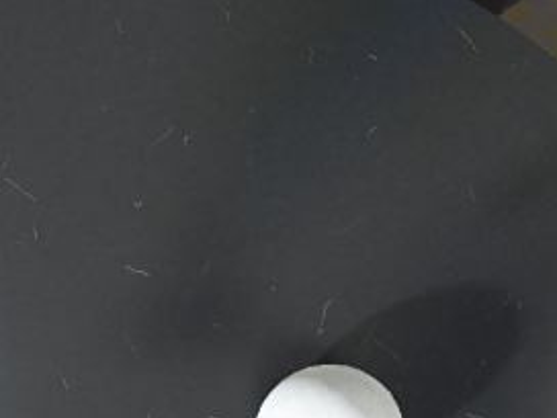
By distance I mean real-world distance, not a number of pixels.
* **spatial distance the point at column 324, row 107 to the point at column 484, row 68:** 9.6 cm
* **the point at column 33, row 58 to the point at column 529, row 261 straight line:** 27.5 cm
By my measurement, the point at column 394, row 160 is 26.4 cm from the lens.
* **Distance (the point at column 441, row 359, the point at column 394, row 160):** 10.3 cm
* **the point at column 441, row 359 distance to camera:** 26.4 cm
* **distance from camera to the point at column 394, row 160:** 26.4 cm
